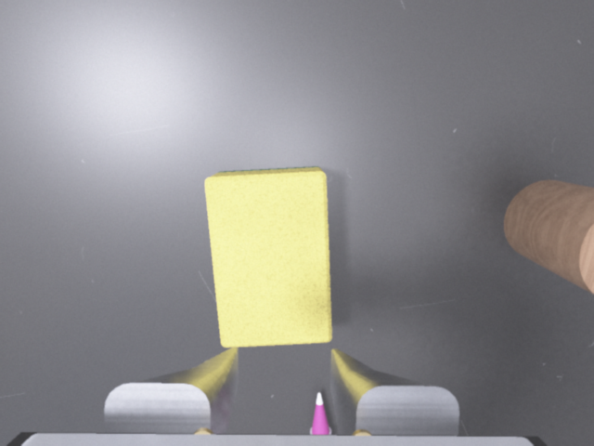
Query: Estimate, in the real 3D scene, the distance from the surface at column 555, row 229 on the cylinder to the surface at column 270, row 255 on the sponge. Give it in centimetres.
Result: 14.8 cm.
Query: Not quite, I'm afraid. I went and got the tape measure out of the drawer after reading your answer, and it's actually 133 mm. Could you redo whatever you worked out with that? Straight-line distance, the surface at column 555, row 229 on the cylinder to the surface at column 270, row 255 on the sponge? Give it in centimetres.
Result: 13.3 cm.
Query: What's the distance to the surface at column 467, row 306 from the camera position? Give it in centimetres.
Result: 24.3 cm.
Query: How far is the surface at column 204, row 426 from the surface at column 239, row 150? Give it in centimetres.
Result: 16.1 cm.
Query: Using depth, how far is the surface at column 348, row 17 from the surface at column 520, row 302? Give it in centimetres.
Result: 18.8 cm.
